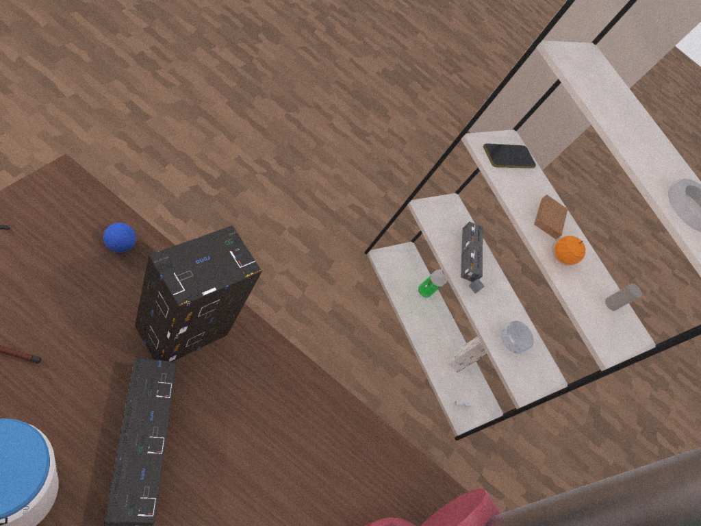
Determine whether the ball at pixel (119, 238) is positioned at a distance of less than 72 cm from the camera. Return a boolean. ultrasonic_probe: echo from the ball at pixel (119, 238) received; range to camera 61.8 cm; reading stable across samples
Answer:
true
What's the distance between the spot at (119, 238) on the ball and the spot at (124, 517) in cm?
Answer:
29.4 cm
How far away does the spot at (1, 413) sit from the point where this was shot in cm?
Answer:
51.7 cm
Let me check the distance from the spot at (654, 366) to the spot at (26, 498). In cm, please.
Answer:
196.1 cm
